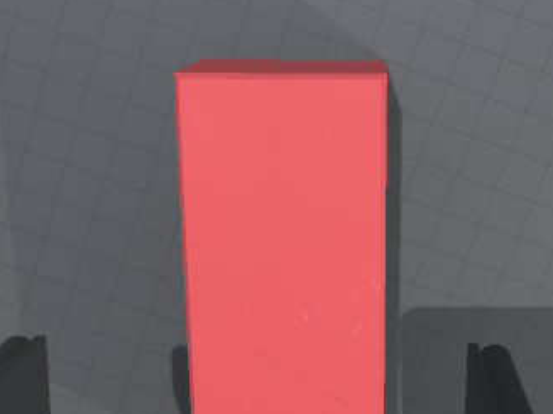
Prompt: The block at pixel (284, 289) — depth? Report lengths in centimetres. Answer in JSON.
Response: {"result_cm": 18.4}

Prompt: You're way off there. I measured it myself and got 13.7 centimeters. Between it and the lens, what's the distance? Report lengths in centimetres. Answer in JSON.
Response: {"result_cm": 13.7}

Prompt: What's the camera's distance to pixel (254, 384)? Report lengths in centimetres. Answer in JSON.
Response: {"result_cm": 14.2}

